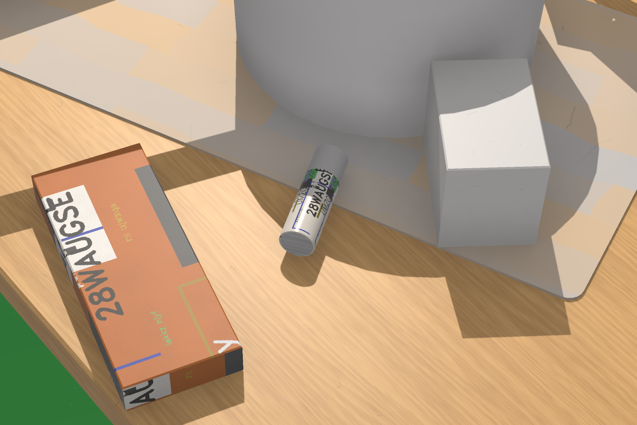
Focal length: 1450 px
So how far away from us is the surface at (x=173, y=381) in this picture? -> about 0.746 meters
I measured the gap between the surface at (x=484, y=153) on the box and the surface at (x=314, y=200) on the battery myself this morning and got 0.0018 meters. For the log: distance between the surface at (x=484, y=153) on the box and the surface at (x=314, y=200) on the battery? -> I think there's been a mix-up: it looks like 0.102 meters, not 0.0018 meters.
